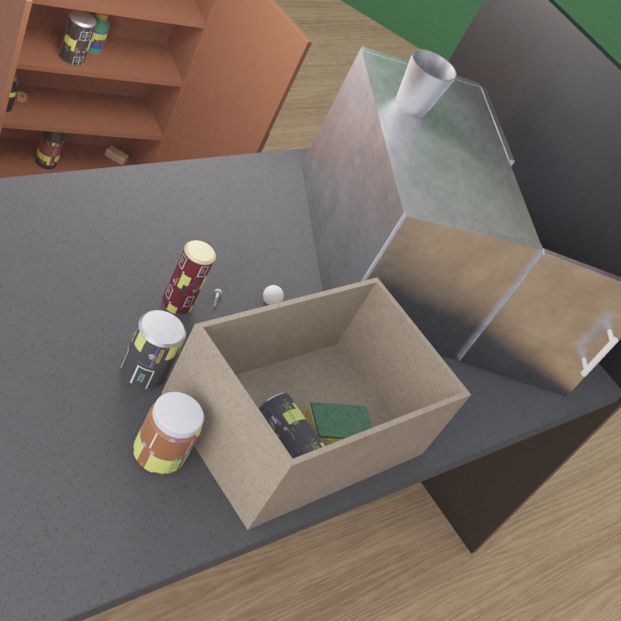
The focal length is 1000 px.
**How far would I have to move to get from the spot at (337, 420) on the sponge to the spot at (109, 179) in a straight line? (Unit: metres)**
0.64

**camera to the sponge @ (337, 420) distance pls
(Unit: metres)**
1.62

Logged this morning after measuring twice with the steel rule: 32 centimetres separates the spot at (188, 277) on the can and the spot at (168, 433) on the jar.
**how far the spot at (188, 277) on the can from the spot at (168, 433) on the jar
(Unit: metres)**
0.32

